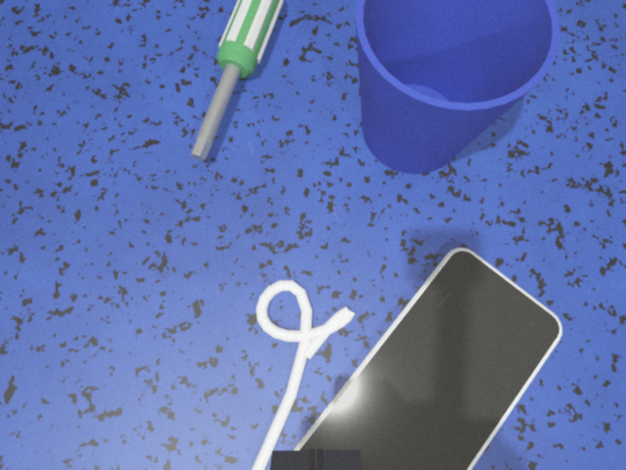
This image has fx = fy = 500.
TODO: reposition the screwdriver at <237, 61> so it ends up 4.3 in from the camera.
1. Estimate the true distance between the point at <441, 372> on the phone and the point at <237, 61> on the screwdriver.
Somewhere around 7.8 in.
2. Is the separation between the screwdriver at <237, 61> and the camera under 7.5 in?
no
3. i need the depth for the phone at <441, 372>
9.6 in.
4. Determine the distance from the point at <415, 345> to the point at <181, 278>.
I'd say 4.9 in.
